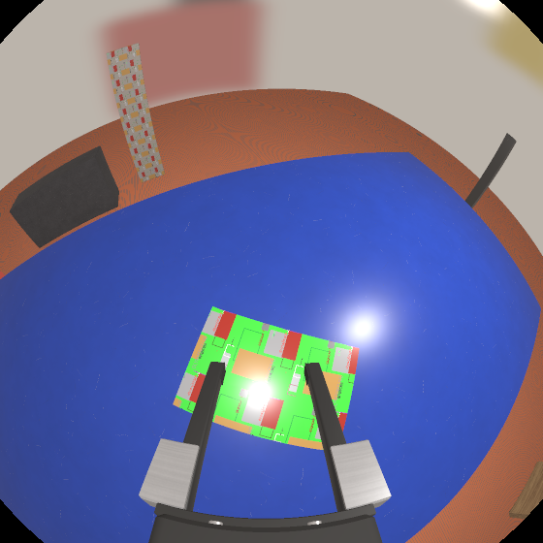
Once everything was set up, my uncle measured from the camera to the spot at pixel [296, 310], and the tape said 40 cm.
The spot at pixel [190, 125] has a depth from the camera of 265.3 cm.
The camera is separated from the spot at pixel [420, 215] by 59.7 cm.
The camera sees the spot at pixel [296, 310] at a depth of 40 cm.
